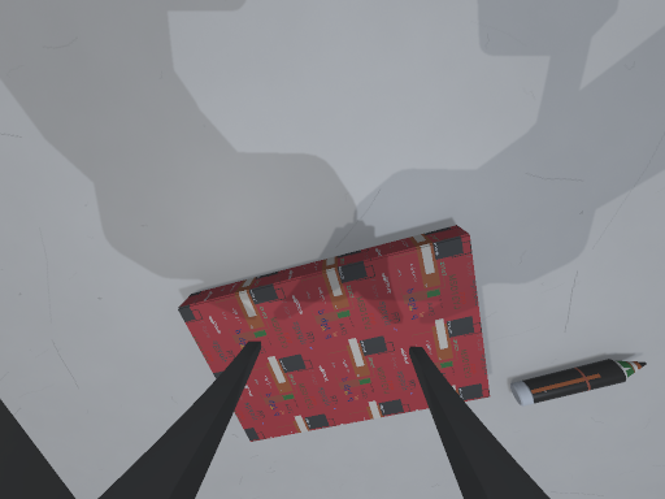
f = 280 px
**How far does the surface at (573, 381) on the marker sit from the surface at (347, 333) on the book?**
168 millimeters.

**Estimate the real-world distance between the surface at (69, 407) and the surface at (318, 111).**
311 millimeters.

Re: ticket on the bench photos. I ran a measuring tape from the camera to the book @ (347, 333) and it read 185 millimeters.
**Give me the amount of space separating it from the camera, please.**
185 millimeters.

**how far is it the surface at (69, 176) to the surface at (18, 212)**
46 millimeters.

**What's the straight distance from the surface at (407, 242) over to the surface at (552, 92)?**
109 millimeters.

